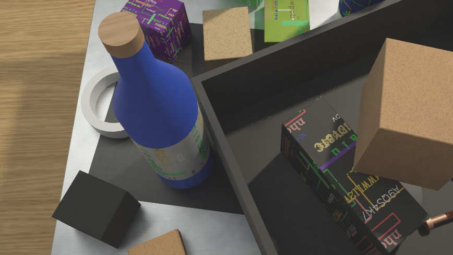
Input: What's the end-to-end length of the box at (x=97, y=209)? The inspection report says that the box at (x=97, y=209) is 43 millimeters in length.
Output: 43 millimeters
